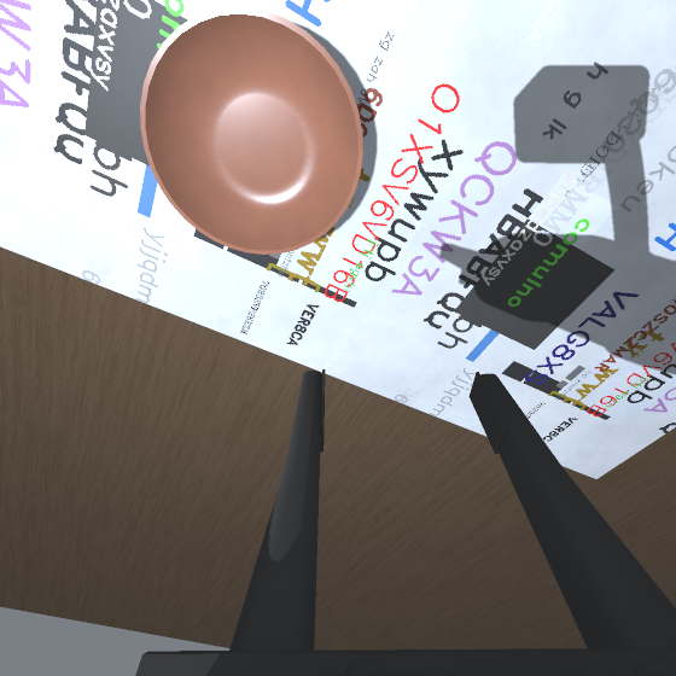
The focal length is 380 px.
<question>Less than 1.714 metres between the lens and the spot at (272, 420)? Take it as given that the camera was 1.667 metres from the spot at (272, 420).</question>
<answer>Yes.</answer>
